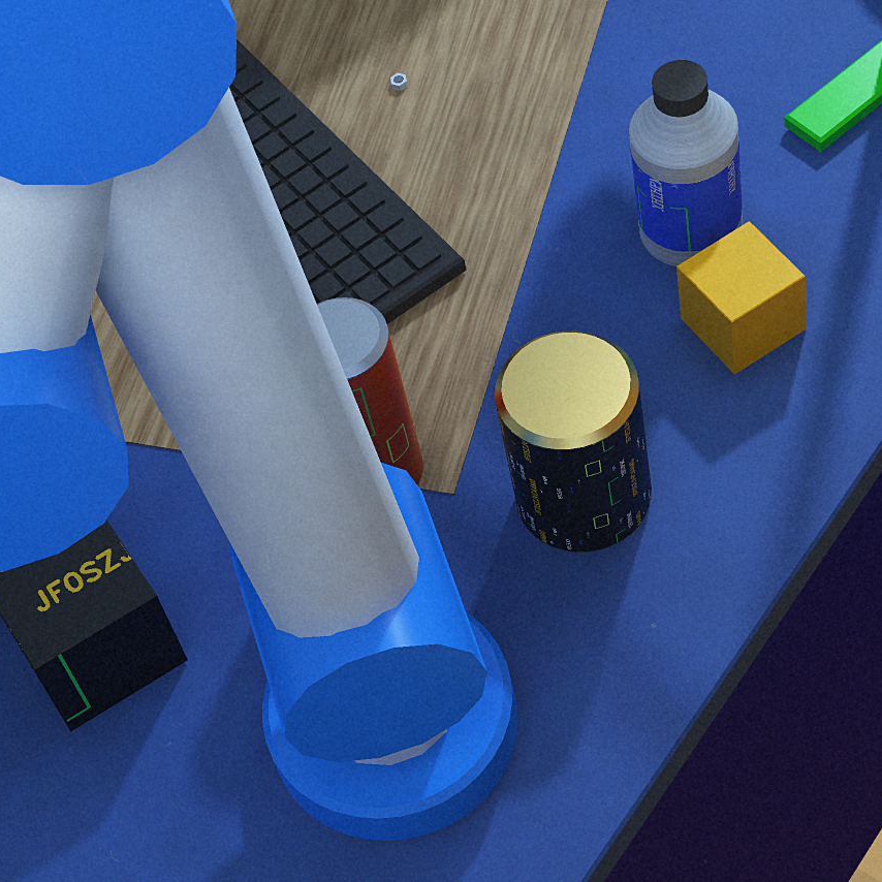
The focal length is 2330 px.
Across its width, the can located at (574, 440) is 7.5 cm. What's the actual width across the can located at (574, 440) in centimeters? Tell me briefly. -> The span of the can located at (574, 440) from edge to edge is 7.5 cm.
